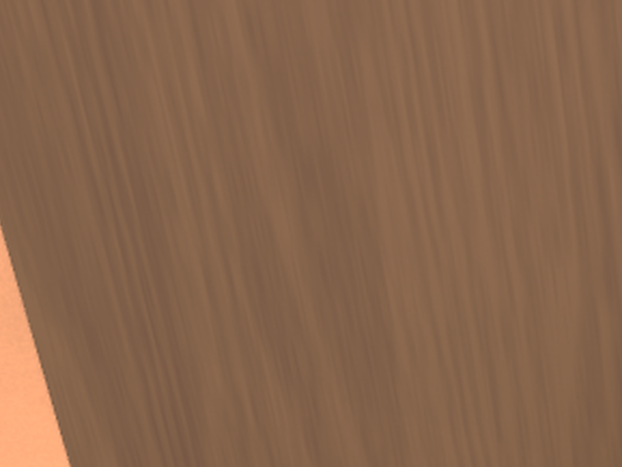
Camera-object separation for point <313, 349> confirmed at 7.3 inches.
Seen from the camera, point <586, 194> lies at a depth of 6.6 inches.
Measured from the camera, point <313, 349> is 7.3 inches away.
